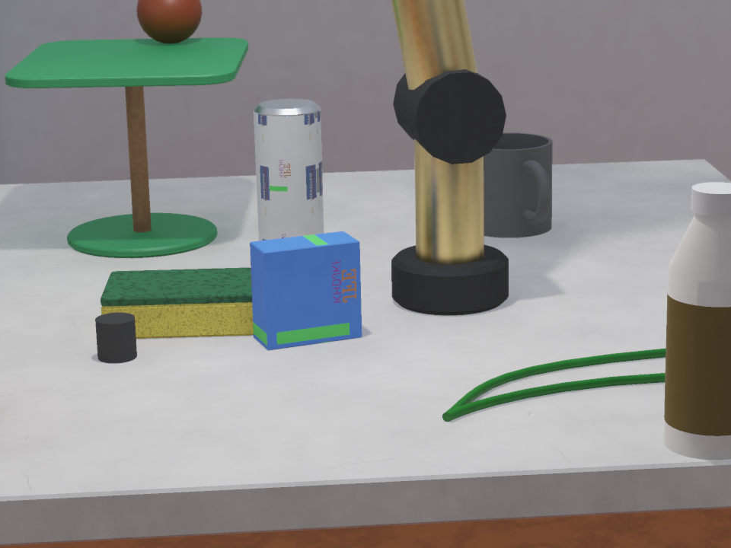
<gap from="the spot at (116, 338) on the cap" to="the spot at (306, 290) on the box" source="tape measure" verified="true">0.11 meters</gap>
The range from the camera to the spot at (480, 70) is 3.35 meters.
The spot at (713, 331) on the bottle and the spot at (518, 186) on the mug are 0.42 meters apart.
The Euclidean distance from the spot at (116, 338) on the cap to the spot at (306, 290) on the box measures 0.11 meters.
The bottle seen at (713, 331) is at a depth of 0.83 meters.
